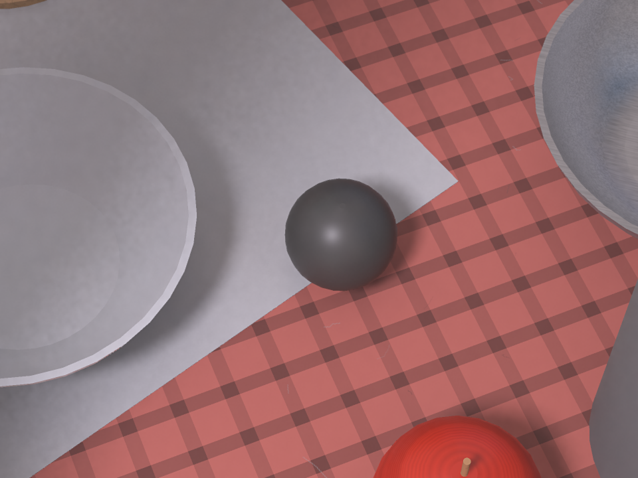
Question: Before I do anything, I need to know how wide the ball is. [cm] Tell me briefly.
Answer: Around 4.2 centimeters, I'd say.

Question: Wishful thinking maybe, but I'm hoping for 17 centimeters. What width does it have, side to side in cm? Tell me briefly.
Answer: About 4.2 centimeters.

